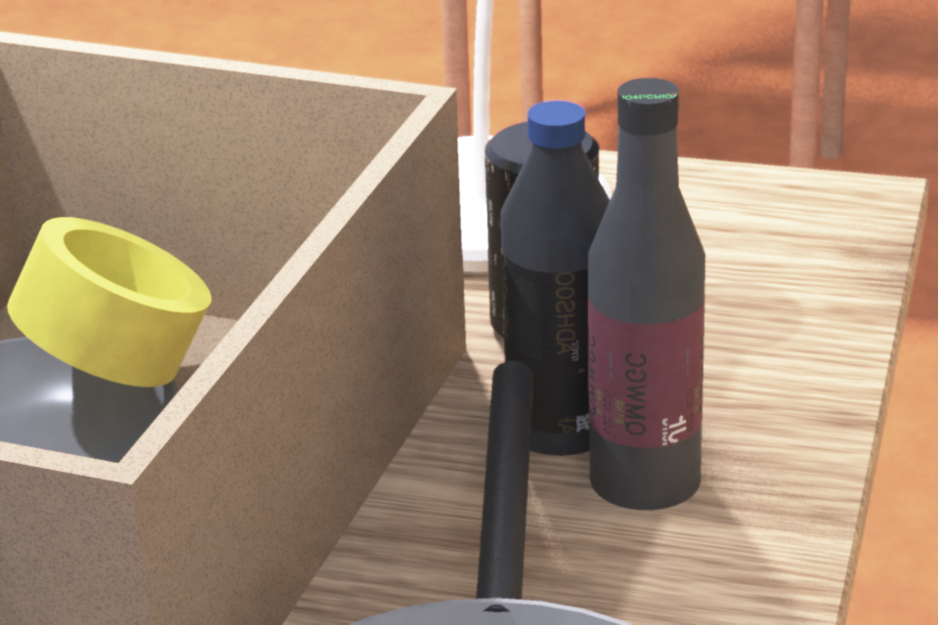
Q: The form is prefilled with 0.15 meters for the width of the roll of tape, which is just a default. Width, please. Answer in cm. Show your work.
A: Distance ~ 129.3 cm
Edge pixels: (26, 263), (190, 342)
Apparent size = sqrt((190 - 26)**2 + (342 - 263)**2) = 182 px
Focal length ~ 2380 px
Real size = distance * apparent size / focal length = 129.3 * 182 / 2380 = 9.9 cm
